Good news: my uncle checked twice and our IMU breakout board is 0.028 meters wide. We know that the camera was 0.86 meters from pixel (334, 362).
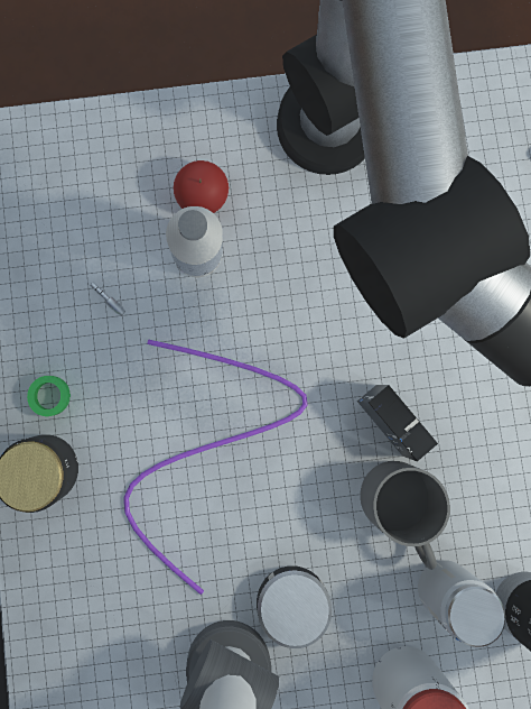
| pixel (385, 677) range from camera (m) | 0.8 |
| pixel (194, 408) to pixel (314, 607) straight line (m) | 0.22 |
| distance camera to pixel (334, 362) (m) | 0.86 |
